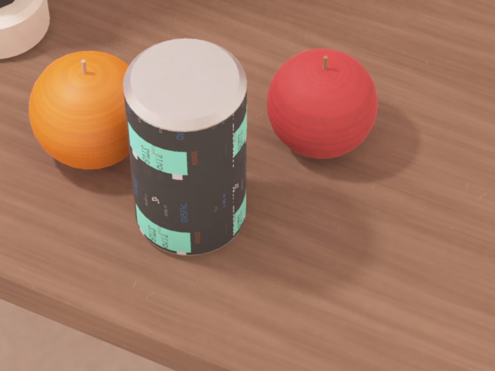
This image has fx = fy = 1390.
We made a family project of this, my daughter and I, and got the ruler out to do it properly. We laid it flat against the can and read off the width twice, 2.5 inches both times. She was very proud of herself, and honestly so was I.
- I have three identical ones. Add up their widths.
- 7.5 inches.
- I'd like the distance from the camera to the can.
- ~28.5 inches.
